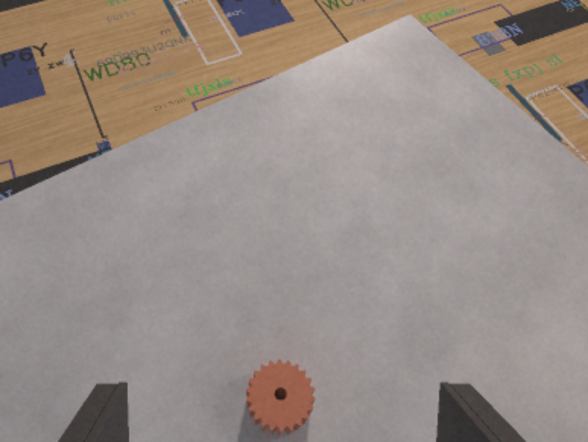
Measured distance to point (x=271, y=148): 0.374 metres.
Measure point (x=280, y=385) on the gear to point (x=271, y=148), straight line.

0.18 metres

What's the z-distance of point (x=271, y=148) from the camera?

0.374 metres

